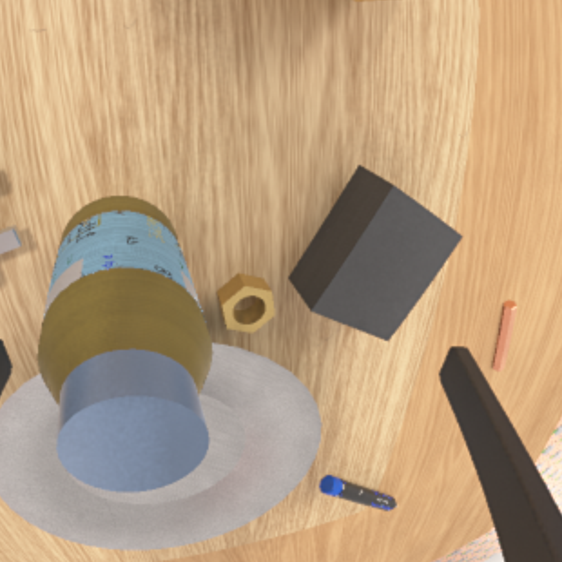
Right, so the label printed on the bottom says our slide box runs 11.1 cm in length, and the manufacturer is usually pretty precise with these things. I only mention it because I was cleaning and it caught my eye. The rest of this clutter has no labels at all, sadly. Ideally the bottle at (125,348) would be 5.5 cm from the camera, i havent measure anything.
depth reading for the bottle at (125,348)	8.1 cm.
